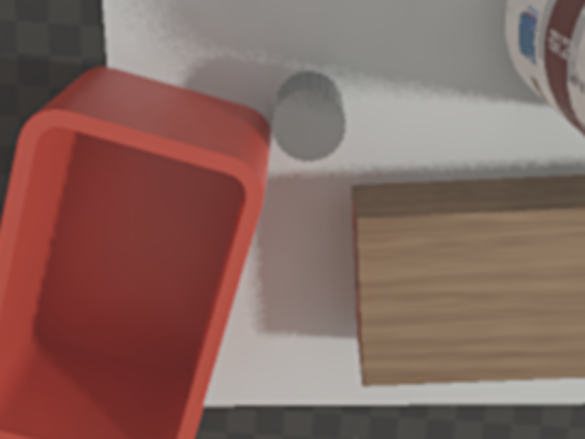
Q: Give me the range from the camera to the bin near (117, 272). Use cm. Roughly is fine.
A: around 35 centimeters
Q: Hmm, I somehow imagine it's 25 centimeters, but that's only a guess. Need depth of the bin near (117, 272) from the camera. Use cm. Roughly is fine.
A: around 35 centimeters
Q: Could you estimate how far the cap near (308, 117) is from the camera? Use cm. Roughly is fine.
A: around 30 centimeters
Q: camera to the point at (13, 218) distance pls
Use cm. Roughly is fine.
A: around 28 centimeters
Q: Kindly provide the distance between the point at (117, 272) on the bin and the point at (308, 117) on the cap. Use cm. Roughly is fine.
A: around 10 centimeters
